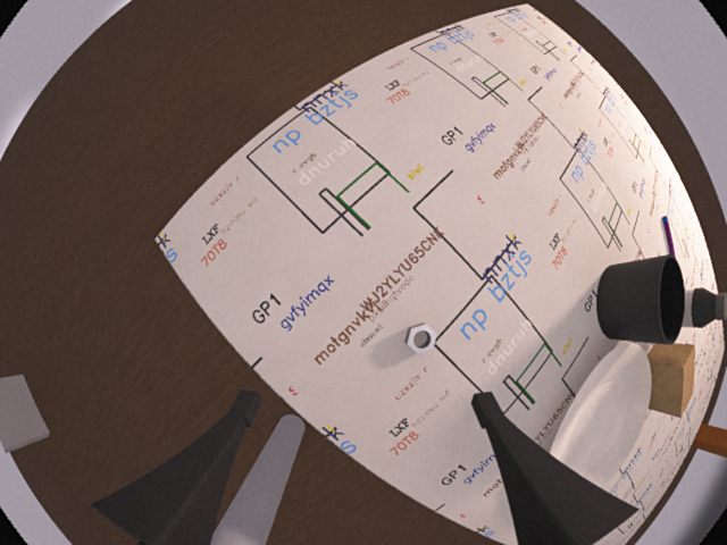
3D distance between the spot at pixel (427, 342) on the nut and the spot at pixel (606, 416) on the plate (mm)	256
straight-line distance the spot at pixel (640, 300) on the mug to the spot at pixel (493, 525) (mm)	266
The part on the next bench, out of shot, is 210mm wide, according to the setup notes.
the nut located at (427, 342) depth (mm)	183
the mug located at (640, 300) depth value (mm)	143
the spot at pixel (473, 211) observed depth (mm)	201
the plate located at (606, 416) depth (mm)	184
